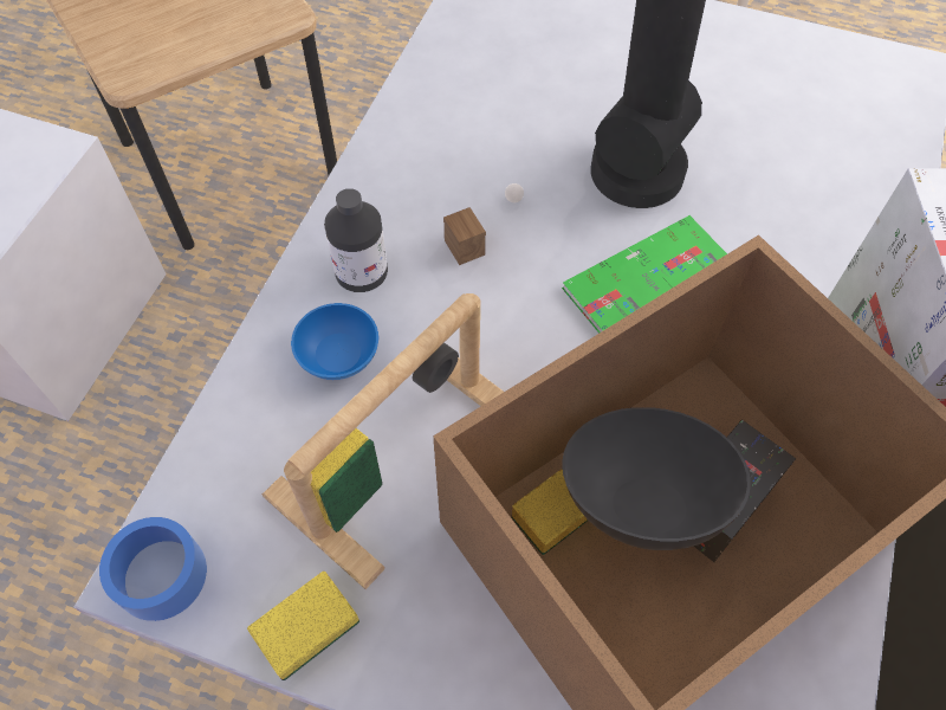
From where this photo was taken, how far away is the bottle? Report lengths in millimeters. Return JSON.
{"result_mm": 1045}

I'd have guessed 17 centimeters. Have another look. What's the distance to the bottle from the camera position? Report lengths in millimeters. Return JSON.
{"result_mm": 1045}

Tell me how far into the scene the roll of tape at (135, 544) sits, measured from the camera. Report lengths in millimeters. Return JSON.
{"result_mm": 938}

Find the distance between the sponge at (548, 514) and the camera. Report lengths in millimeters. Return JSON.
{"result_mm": 937}

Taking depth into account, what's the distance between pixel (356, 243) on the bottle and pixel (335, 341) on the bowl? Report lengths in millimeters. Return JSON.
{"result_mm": 128}

